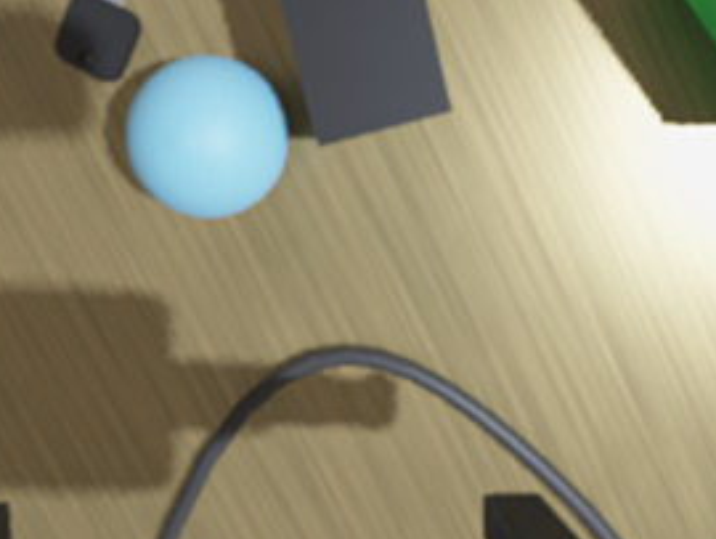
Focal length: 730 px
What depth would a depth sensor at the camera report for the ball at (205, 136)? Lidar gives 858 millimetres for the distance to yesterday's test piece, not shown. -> approx. 159 millimetres
